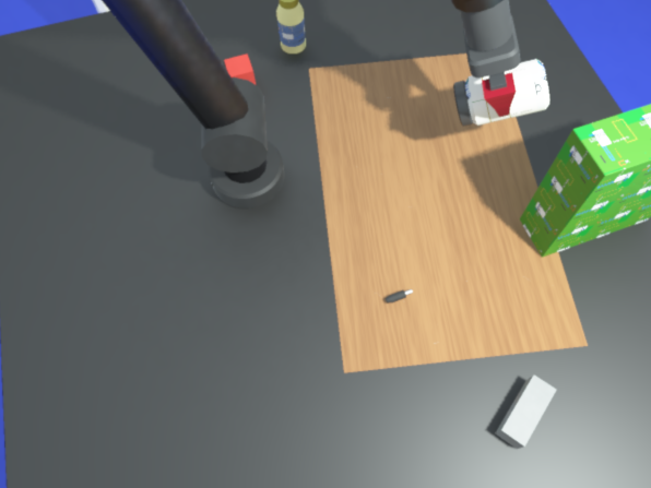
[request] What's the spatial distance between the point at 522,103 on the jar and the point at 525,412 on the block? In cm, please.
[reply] 36.9 cm.
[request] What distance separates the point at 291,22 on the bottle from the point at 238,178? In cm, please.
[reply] 28.3 cm.
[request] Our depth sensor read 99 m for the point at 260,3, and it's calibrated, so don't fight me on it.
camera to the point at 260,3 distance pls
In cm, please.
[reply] 99 m can't be right. It looks like about 98.6 cm.
